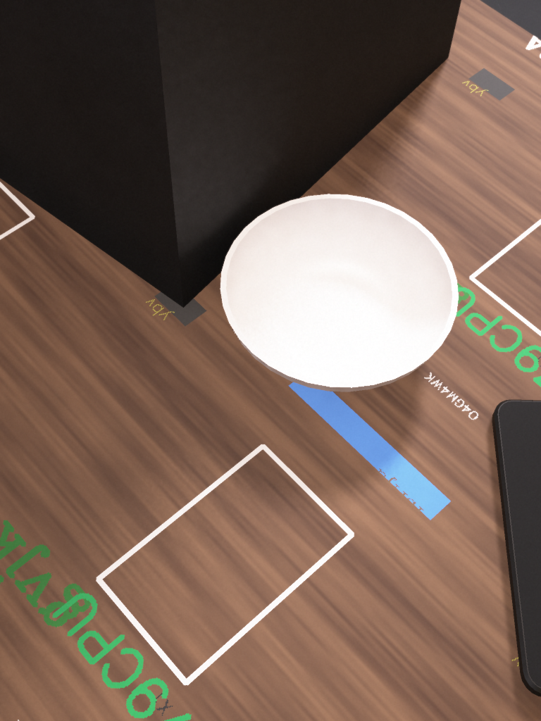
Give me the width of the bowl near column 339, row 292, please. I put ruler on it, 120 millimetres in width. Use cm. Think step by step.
True size ≈ 12.0 cm (from the question)
Answer: 12.0 cm
